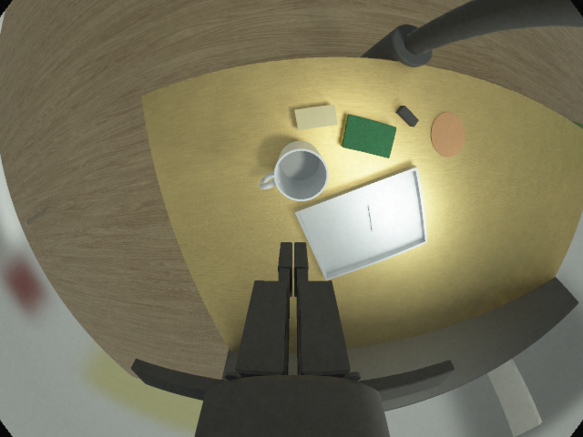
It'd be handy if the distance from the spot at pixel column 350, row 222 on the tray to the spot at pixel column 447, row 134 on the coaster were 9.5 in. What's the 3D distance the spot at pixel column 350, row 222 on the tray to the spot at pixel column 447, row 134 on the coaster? about 11.6 in
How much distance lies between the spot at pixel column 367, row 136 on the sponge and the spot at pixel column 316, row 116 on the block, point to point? about 3.9 in
